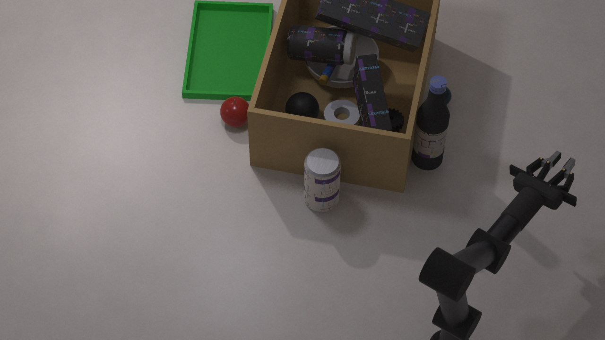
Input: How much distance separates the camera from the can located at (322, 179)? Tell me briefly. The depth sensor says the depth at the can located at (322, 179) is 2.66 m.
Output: The stated value is 2.66 m.
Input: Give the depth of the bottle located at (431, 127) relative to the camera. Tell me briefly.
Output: It's 2.71 m away.
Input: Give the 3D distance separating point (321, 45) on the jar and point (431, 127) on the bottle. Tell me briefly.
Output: Straight line: 0.36 m.
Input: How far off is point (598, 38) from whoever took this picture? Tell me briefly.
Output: The depth is 3.09 m.
